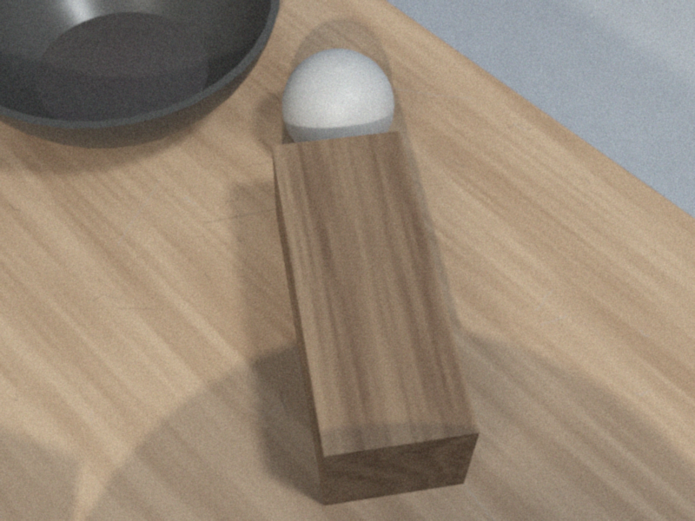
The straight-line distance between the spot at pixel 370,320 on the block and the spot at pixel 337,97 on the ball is 9 centimetres.
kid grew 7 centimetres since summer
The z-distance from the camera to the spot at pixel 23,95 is 37 centimetres.
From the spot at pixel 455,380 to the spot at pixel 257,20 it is 17 centimetres.
